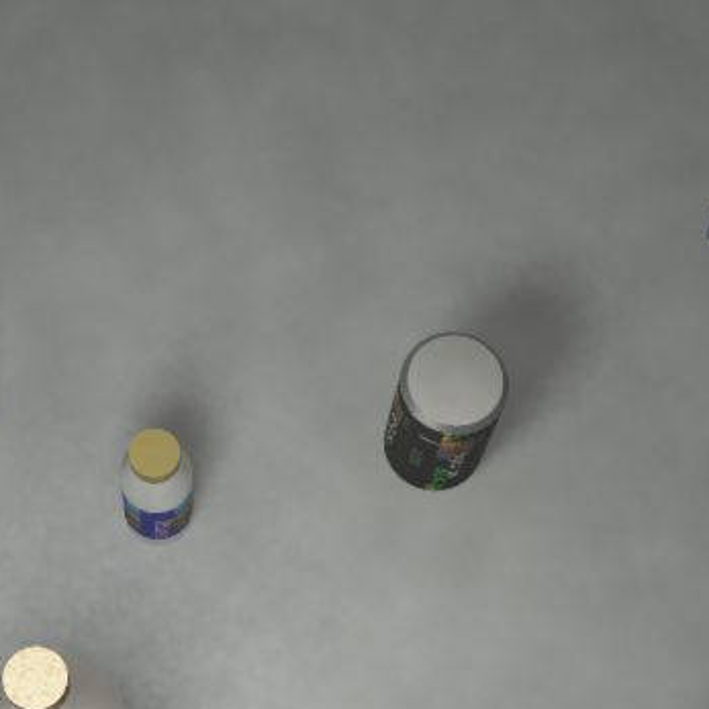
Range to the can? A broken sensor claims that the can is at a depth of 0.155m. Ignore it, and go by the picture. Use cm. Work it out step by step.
Actual size ≈ 6.2 cm
Edge pixels: (395, 395), (494, 428)
Apparent size = √((494 − 395)² + (428 − 395)²) = 104 px
Focal length ≈ 1940 px
Depth = focal length × actual size ÷ apparent size = 1940 × 6.2 ÷ 104 = 115.7 cm
